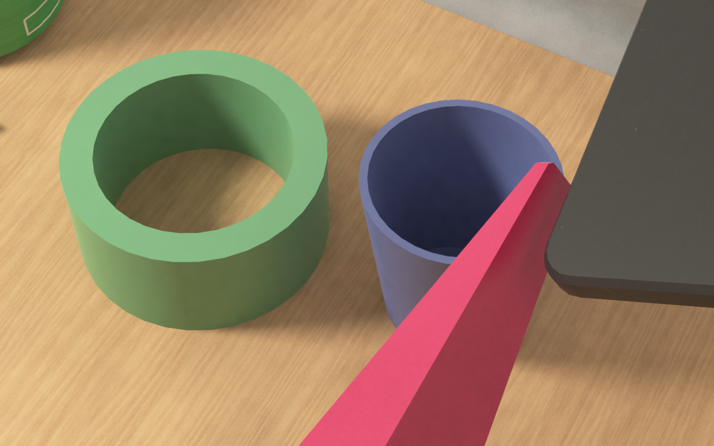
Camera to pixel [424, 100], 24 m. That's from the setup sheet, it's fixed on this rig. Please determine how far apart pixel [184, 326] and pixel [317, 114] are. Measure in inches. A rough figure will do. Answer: 4 inches.
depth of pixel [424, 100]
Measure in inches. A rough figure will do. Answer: About 24 inches, going by the photo. Is 24 m a typo?
